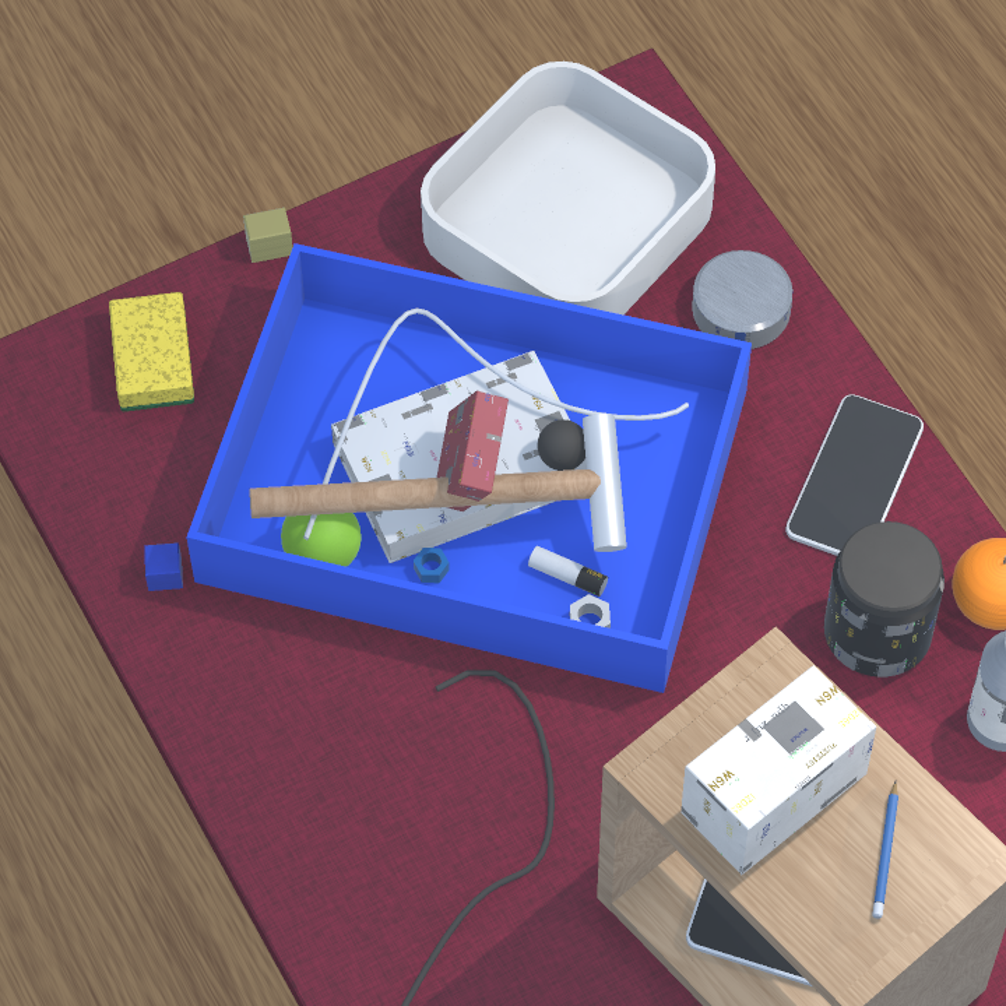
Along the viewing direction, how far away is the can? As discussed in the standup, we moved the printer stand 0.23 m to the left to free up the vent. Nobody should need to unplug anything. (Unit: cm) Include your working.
True span ~ 8.4 cm
Edge pixels: (696, 281), (789, 312)
Span in pixels = sqrt((789 - 696)**2 + (312 - 281)**2) = 98 px
Focal length ~ 3230 px
Depth = focal length * true span / span in pixels = 3230 * 8.4 / 98 = 276.9 cm
